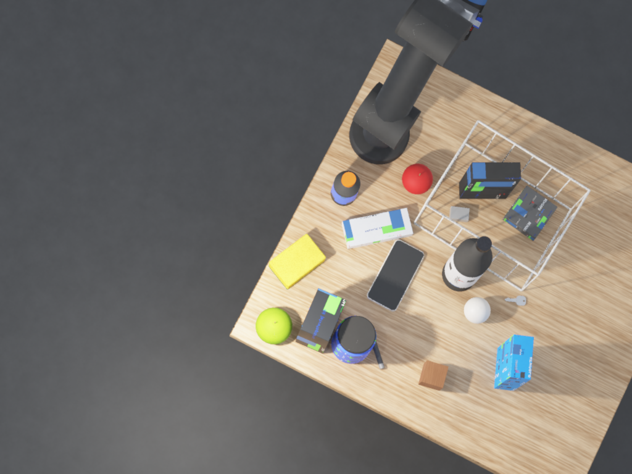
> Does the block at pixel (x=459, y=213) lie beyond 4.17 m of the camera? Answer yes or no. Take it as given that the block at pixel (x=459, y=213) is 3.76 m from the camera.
no
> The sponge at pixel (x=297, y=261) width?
0.08 m wide.
